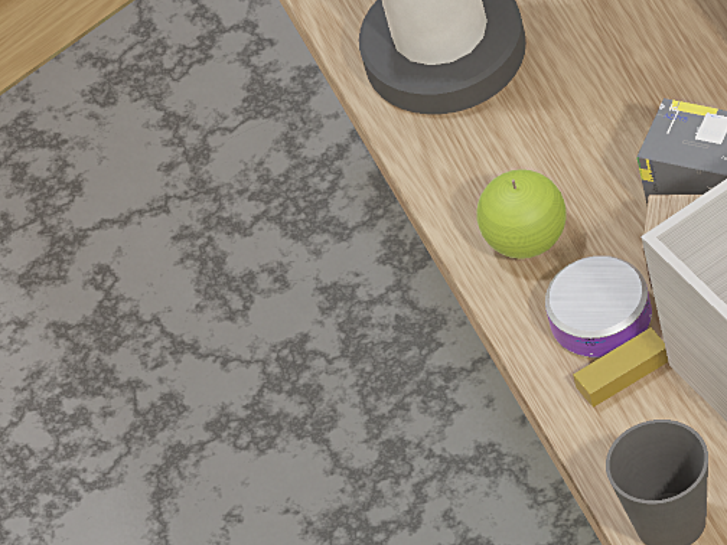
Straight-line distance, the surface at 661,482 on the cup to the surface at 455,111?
Looks like 0.46 m.
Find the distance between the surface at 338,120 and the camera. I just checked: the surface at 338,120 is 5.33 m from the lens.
Depth: 5.33 m.
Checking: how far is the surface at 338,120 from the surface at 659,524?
It comes to 1.67 m.
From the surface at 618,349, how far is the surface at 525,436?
1.14 m
